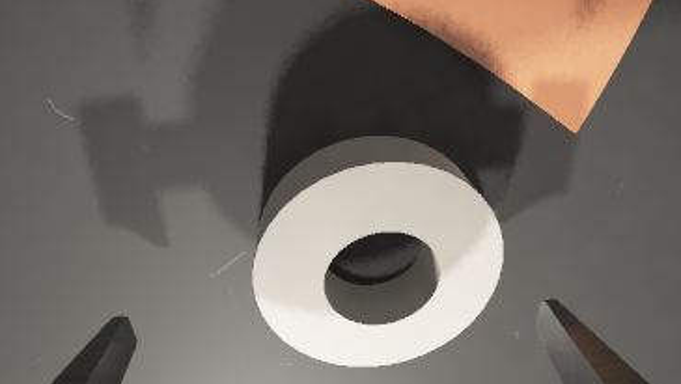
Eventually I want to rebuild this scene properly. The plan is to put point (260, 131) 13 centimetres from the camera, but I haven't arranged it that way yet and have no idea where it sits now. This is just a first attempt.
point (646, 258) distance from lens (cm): 14.7
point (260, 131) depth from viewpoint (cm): 11.1
